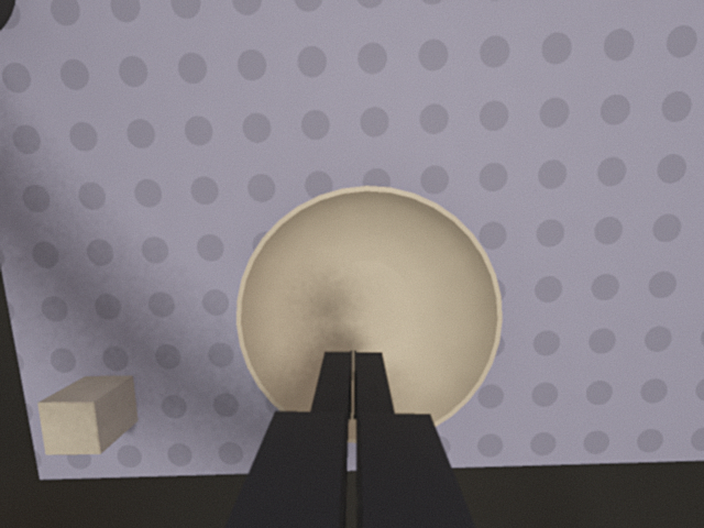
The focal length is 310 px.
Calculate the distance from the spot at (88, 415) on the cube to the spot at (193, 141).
8.6 in
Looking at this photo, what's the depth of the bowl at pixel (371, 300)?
10 in
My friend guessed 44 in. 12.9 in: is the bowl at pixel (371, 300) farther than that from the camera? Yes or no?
no
